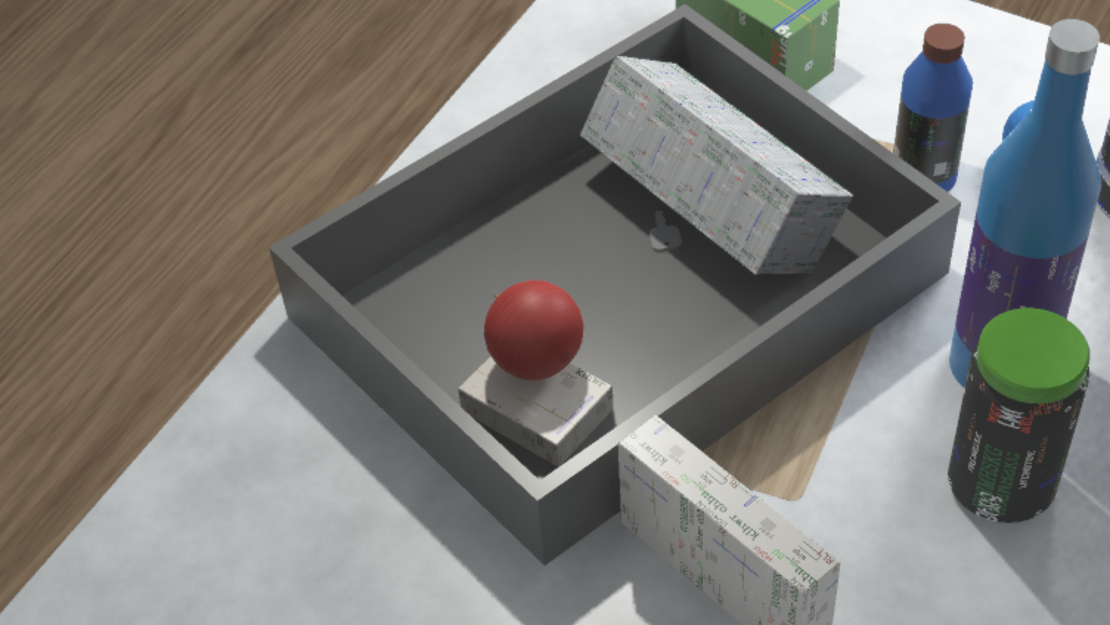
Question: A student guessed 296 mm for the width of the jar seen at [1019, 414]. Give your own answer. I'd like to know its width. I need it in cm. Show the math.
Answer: Distance from the camera ≈ 114.4 cm
Edge pixels: (963, 399), (1073, 431)
Size in the image = √((1073 - 963)² + (431 - 399)²) = 115 px
Focal length ≈ 1780 px
Actual size = distance from the camera × size in the image / focal length = 114.4 × 115 / 1780 = 7.4 cm
